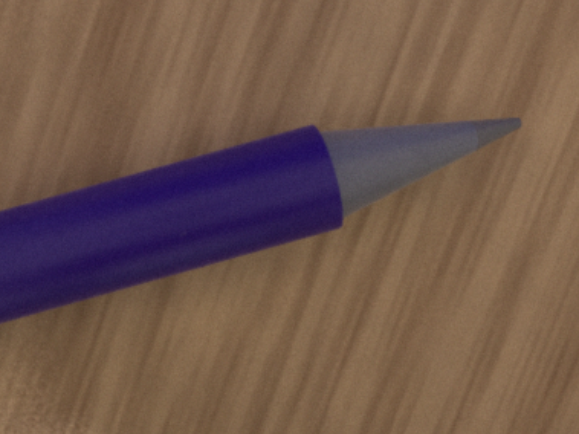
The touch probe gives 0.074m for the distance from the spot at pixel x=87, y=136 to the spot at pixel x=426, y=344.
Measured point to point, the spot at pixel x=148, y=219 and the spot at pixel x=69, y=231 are 0.013m apart.
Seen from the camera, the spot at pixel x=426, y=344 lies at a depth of 0.143m.
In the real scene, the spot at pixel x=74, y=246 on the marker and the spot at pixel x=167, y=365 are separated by 0.034m, point to point.
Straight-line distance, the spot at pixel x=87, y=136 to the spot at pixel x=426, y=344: 0.074m.
